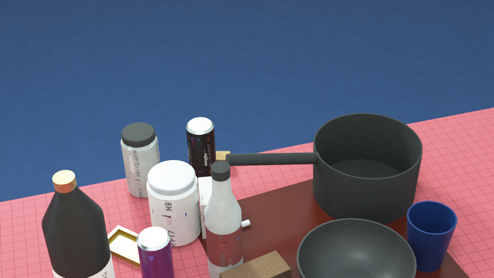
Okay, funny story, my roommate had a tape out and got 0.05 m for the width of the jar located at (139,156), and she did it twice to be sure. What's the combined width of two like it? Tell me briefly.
It works out to 0.1 m.

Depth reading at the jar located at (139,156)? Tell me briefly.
That's 1.06 m.

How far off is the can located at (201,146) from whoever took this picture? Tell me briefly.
1.08 m from the camera.

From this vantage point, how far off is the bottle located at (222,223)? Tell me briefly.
It's 0.91 m away.

